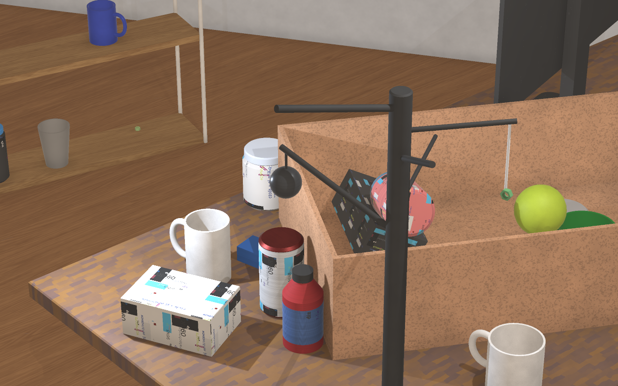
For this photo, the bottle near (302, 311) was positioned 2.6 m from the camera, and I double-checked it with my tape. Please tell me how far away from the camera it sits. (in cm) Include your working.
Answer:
Depth ≈ 260.0 cm (your figure)
There's nothing to calculate: the depth is 260.0 cm.
